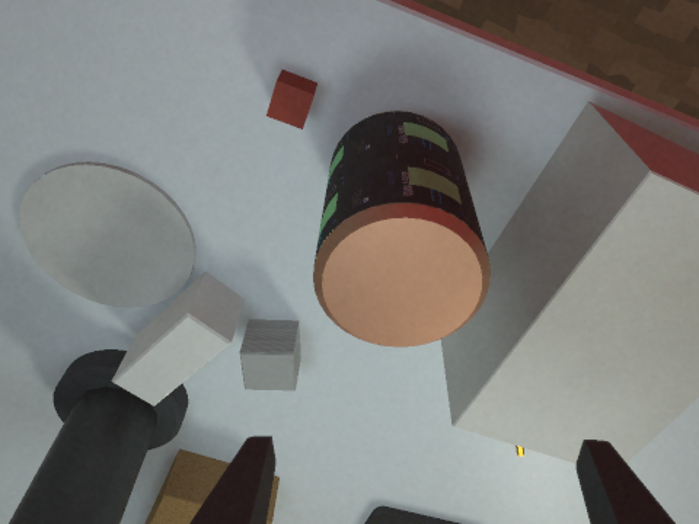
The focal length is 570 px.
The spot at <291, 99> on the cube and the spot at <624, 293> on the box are 18.5 cm apart.
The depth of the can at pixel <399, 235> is 22.1 cm.
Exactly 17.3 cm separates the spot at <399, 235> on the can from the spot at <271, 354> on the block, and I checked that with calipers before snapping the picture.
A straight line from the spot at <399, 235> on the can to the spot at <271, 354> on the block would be 17.3 cm long.
